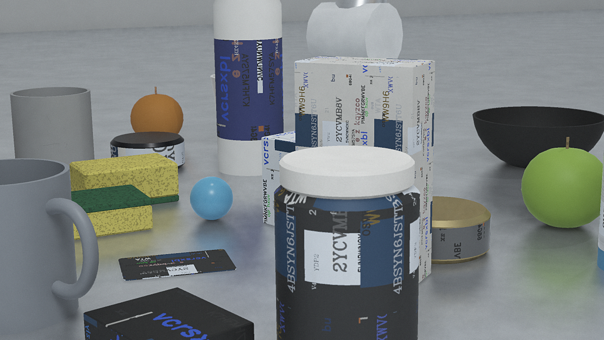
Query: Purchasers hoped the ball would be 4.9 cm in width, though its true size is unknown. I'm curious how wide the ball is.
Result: 3.9 cm
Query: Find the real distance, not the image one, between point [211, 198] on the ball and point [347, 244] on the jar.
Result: 35.6 cm
